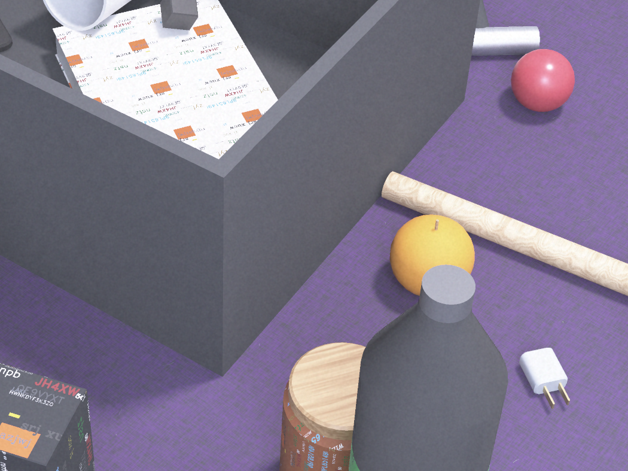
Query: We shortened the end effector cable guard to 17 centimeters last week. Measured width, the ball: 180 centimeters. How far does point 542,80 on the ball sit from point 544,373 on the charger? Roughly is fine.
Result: They're about 32 centimeters apart.
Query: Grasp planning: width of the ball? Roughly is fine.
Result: It looks closer to 6 centimeters, so I'd double-check that 180 centimeters.
